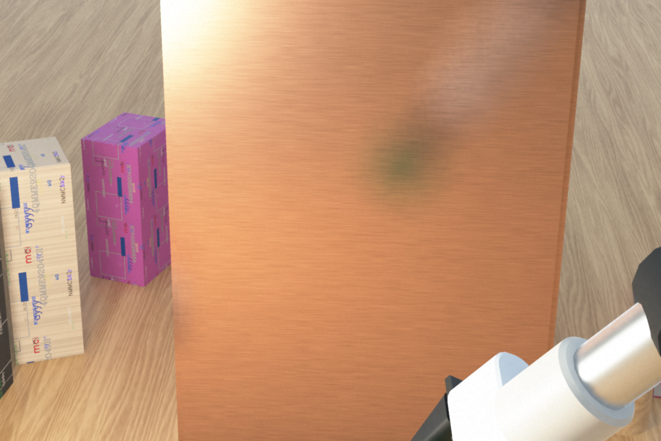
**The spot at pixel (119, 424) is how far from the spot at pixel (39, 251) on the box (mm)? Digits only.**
185

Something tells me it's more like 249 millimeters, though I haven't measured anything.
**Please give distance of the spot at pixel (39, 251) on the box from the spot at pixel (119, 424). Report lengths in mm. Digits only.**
185

